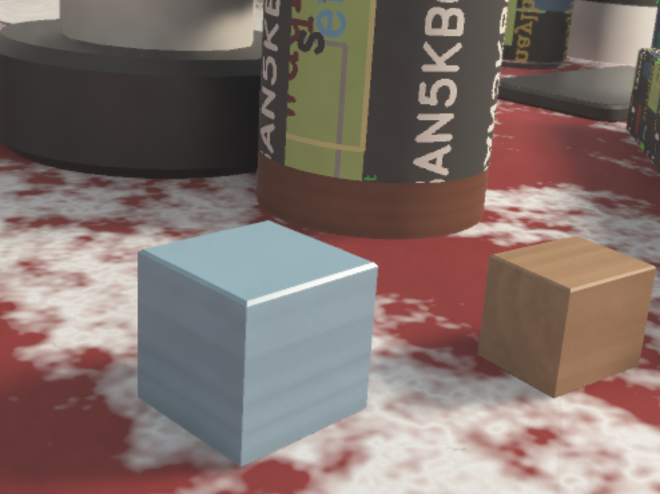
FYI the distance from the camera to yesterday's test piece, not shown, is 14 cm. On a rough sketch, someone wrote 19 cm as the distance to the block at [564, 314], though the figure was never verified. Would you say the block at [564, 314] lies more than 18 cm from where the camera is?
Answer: No
